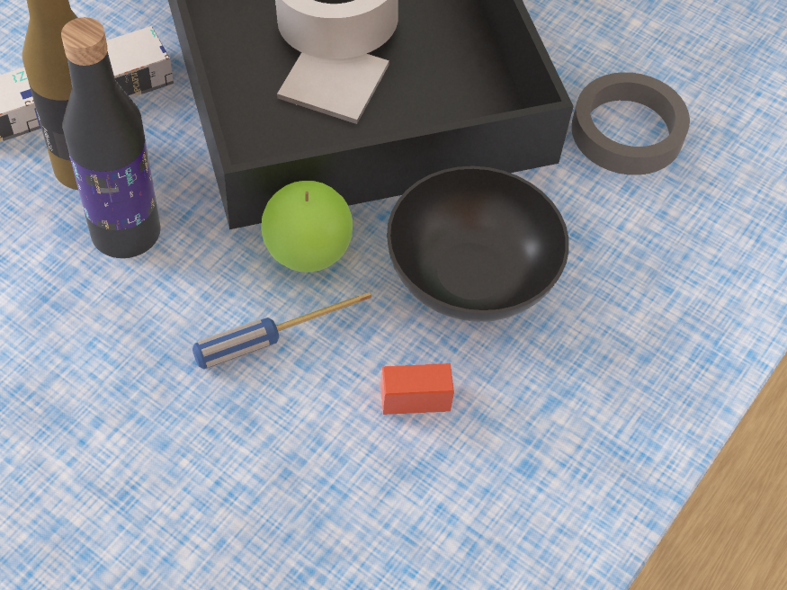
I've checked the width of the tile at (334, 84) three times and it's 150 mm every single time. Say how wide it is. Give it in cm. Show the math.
Real size ≈ 15.0 cm (as stated)
So the width is 15.0 cm.
